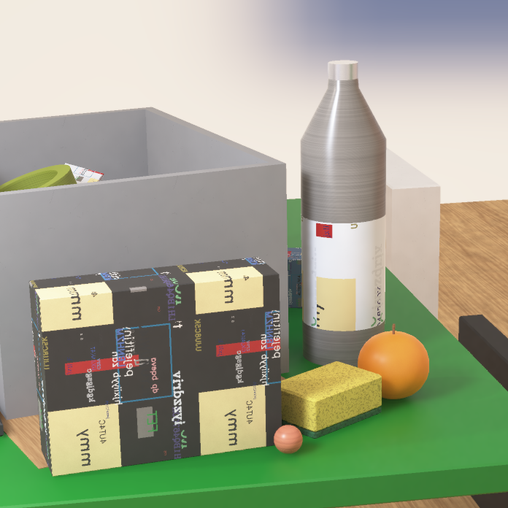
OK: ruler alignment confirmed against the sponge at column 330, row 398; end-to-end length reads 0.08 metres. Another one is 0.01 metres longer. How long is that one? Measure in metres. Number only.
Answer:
0.09
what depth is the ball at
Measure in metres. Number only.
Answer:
0.97
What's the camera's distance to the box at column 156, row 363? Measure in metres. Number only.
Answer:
0.95
